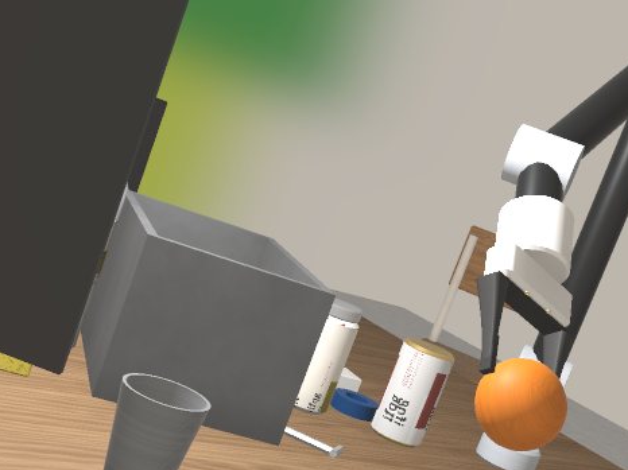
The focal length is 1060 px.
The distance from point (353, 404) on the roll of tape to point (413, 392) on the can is 9cm.
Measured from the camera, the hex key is 115cm away.
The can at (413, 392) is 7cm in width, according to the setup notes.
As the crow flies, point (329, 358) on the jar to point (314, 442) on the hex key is 15cm.
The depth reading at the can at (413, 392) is 138cm.
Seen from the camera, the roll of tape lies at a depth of 144cm.
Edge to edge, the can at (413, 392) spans 7cm.
